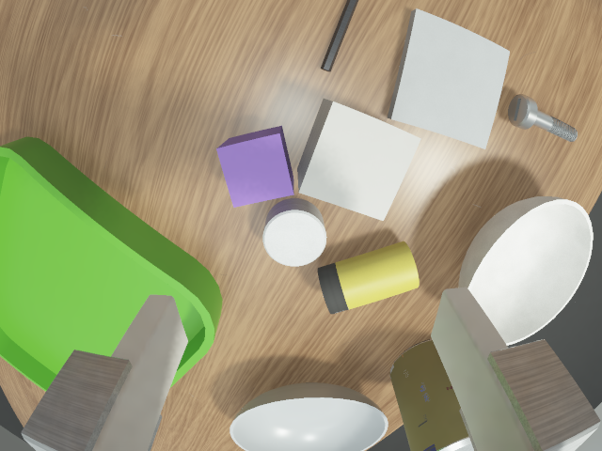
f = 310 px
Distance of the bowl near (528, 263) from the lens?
I'd say 21.5 cm.
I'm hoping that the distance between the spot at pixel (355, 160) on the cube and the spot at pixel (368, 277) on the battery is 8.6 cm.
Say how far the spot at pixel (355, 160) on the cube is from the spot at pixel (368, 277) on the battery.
Roughly 7.9 cm in a straight line.
